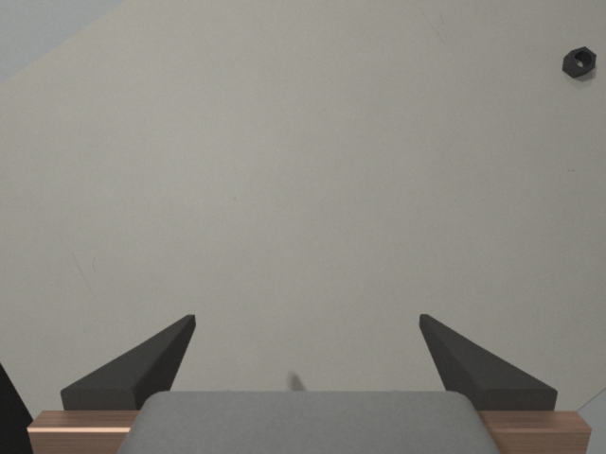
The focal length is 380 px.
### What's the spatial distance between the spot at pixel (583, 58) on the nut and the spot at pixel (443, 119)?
approx. 8.1 centimetres

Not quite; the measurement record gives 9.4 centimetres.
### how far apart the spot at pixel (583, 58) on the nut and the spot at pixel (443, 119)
9.4 centimetres

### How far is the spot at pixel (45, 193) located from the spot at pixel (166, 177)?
approx. 7.6 centimetres

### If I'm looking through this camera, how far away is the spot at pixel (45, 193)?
approx. 23.8 centimetres

